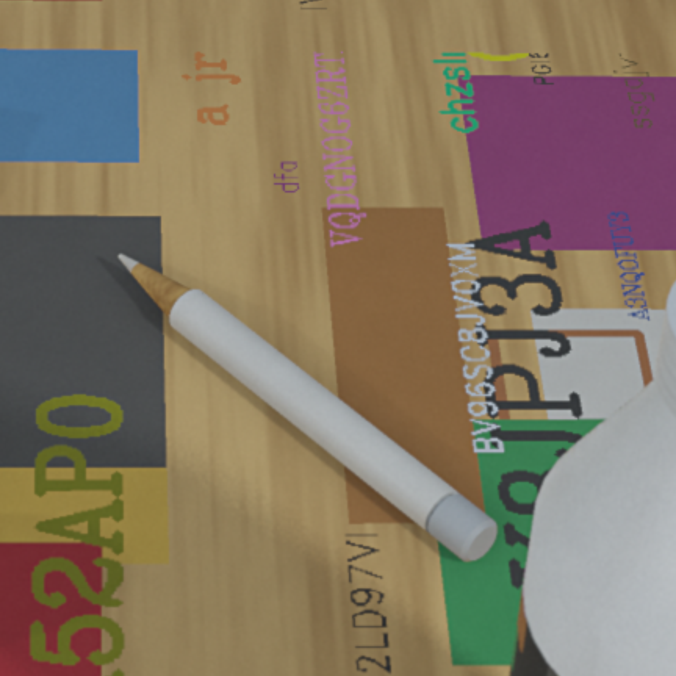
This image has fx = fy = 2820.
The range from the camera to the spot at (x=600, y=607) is 42 centimetres.
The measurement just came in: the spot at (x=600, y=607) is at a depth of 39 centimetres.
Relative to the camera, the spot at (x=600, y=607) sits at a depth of 39 centimetres.
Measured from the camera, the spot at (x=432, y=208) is 61 centimetres away.
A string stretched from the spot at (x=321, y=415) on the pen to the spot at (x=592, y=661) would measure 16 centimetres.
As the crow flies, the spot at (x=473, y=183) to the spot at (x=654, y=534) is 24 centimetres.
